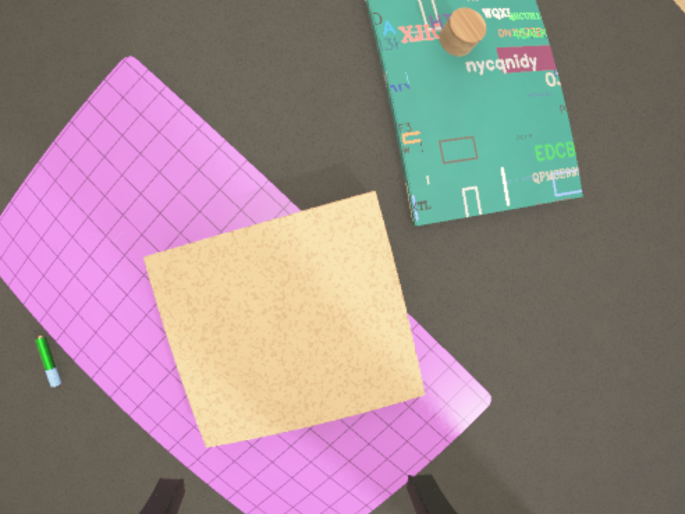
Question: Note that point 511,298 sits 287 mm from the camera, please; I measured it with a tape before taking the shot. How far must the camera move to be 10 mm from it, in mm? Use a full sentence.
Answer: Going by the figure you gave, it's 277 mm.

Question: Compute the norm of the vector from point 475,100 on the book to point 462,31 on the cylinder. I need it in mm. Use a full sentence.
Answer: Measured in 3D, the distance from point 475,100 on the book to point 462,31 on the cylinder is 46 mm.

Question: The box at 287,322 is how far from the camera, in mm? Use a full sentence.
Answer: The box at 287,322 sits 252 mm from the camera.

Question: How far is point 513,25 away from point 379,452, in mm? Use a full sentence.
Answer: As the crow flies, point 513,25 to point 379,452 is 298 mm.

